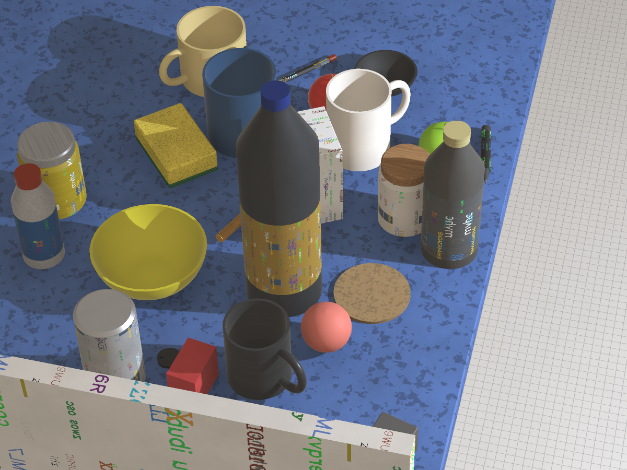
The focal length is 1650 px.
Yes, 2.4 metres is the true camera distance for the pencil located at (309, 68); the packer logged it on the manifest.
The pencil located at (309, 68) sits 2.4 metres from the camera.
